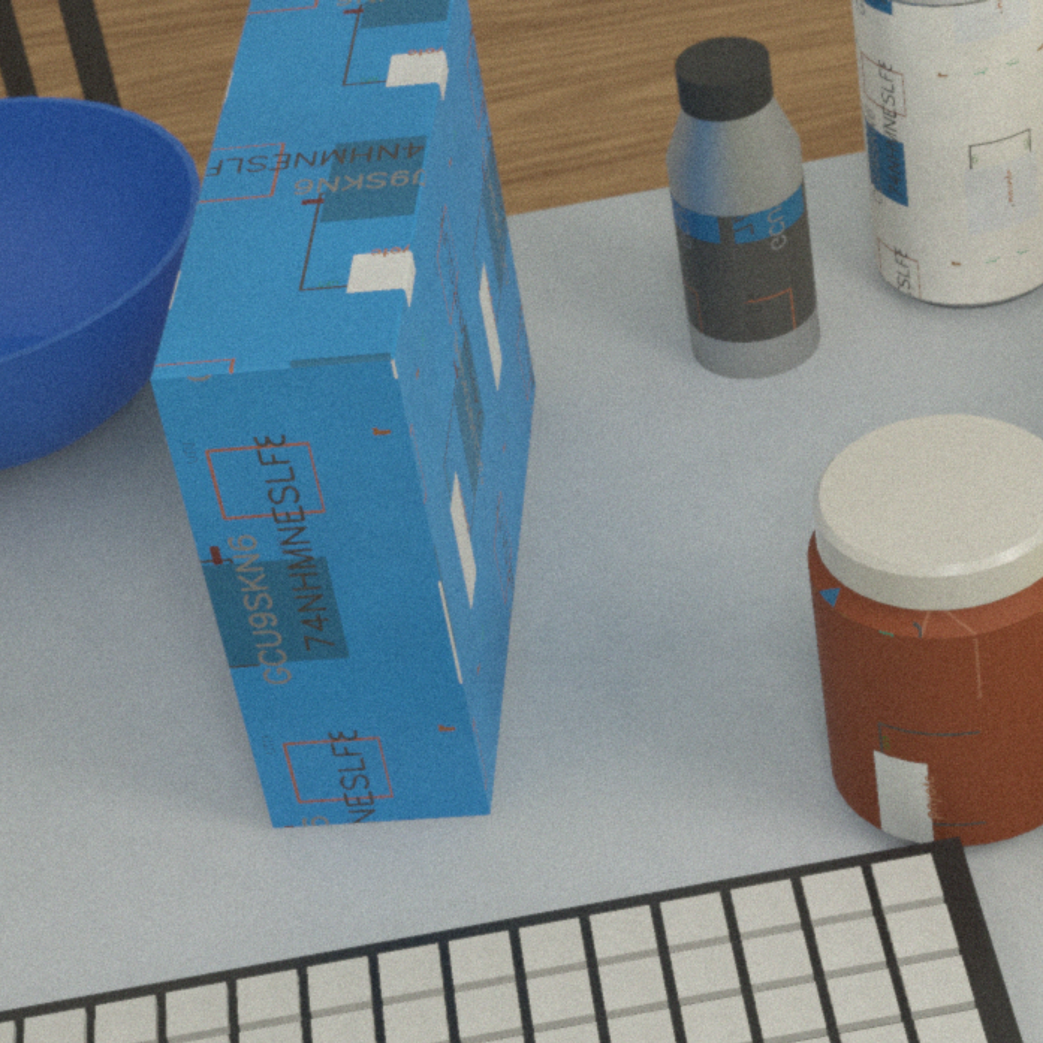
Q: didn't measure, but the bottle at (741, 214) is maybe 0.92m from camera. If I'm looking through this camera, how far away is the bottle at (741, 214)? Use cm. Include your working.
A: Physical size ≈ 4.3 cm
Endpoints: (674, 215), (806, 199)
Size in the image = √((806 - 674)² + (215 - 199)²) = 133 px
Focal length ≈ 3150 px
Distance from the camera = focal length · physical size / size in the image = 3150 · 4.3 / 133 = 101.8 cm
